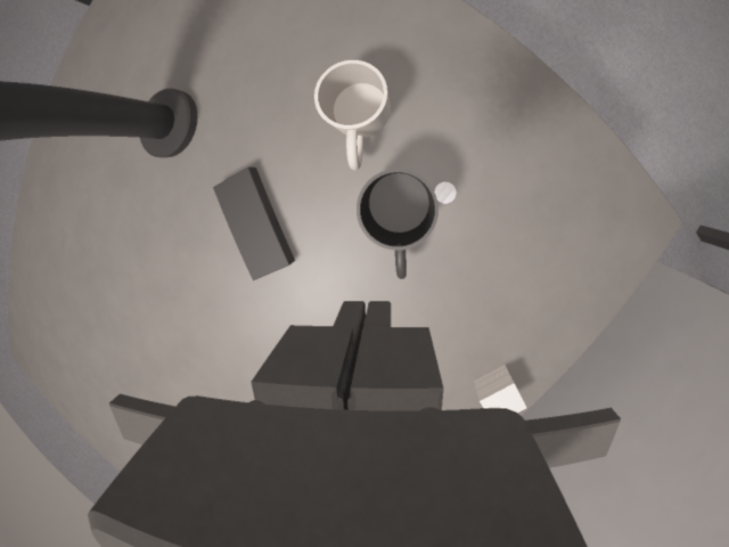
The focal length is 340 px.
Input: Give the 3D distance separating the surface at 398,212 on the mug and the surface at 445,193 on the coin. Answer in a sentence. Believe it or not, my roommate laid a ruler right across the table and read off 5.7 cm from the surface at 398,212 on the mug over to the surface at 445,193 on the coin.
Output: Between the surface at 398,212 on the mug and the surface at 445,193 on the coin, the distance is 5.7 cm.
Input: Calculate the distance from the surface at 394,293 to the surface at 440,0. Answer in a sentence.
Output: The Euclidean distance from the surface at 394,293 to the surface at 440,0 measures 35.5 cm.
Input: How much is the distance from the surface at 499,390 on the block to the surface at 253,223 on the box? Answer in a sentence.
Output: In the real scene, the surface at 499,390 on the block and the surface at 253,223 on the box are separated by 34.8 cm, point to point.
